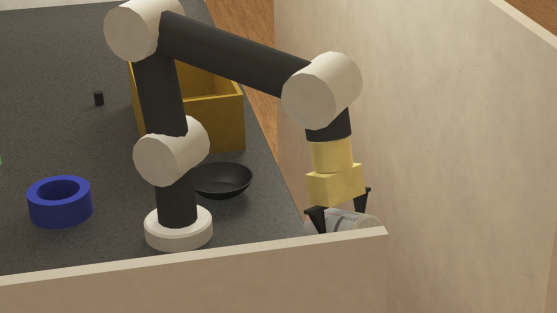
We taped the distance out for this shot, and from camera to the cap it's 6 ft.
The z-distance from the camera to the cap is 6 ft.
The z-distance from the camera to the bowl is 5 ft.
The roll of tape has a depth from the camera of 5 ft.
